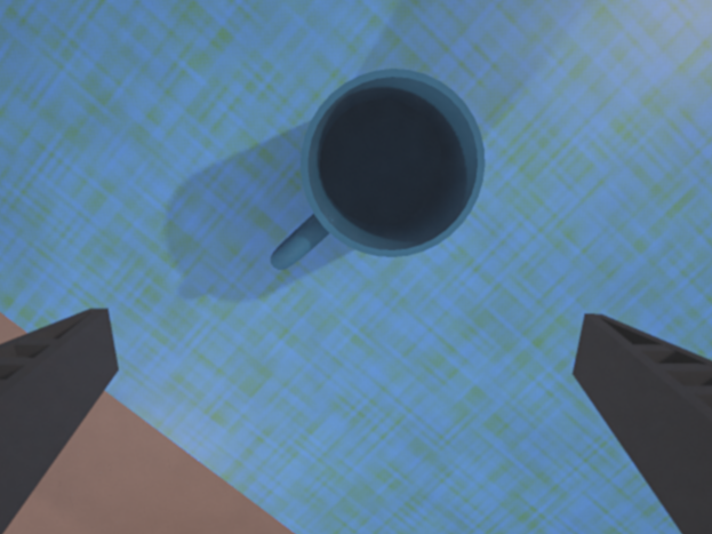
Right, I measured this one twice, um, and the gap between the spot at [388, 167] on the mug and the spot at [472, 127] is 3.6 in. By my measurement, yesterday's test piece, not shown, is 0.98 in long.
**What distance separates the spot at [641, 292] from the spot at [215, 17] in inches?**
12.2 in.

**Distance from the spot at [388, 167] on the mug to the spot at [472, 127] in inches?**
3.6 in.

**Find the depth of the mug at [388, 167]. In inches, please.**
11.6 in.

